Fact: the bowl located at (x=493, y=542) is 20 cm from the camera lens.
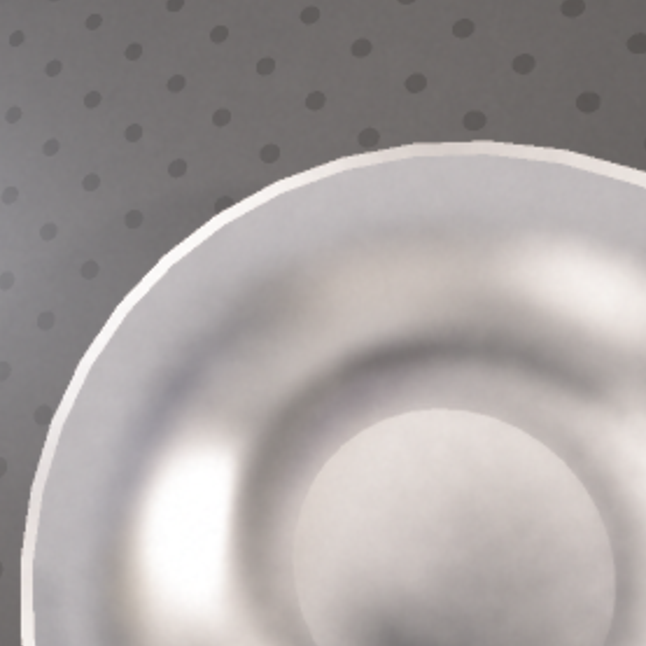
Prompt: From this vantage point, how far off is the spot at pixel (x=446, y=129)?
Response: 23 cm from the camera.

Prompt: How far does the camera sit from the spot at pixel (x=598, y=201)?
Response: It's 17.8 cm away.

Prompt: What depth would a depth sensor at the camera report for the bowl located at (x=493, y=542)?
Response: It's 20 cm.

